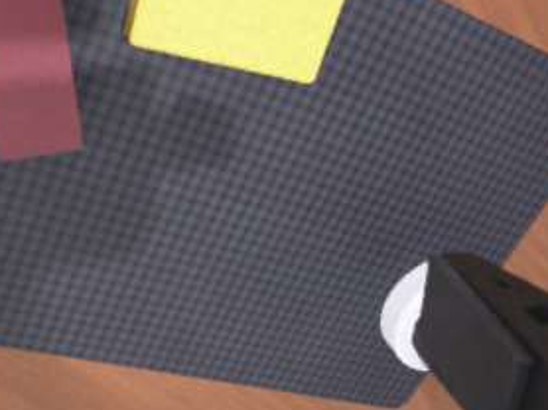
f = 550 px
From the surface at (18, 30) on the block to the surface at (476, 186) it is 310 millimeters.
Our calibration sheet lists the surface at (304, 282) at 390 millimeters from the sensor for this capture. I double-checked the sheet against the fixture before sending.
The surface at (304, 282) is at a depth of 390 millimeters.
